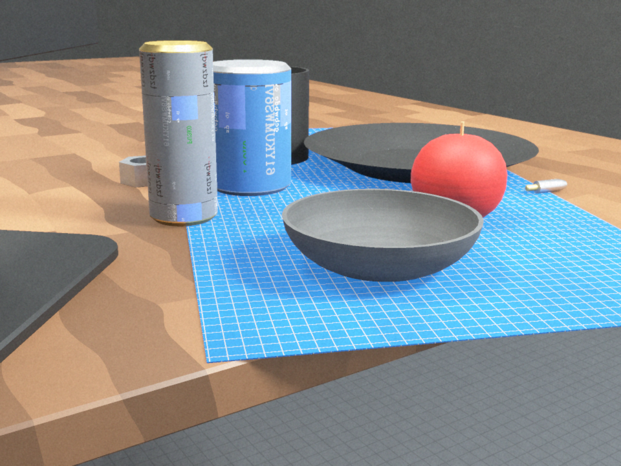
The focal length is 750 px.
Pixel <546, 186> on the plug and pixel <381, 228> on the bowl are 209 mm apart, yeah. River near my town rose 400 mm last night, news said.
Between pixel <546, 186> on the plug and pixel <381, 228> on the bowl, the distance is 209 mm.
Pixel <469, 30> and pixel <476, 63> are 158 mm apart.
